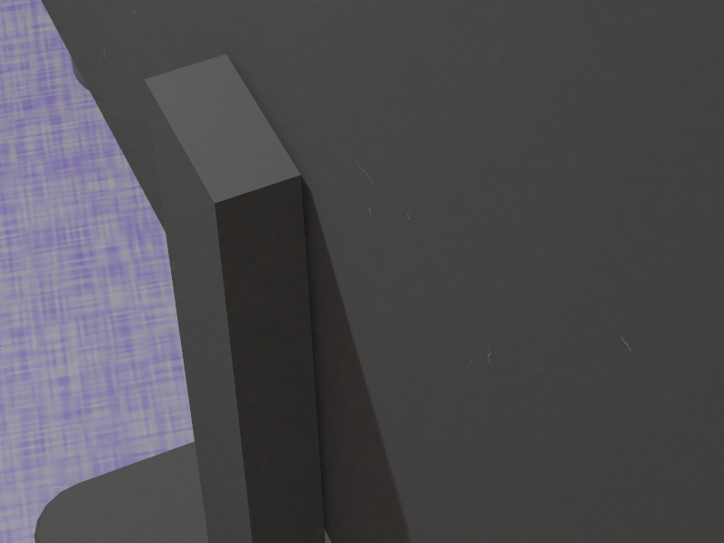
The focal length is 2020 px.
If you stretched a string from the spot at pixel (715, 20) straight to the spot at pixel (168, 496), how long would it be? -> 54 centimeters
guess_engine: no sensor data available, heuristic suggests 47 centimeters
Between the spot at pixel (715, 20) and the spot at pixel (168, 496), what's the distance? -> 54 centimeters
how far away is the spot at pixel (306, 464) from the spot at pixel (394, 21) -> 23.1 centimeters
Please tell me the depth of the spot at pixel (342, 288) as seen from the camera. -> 54.7 centimeters
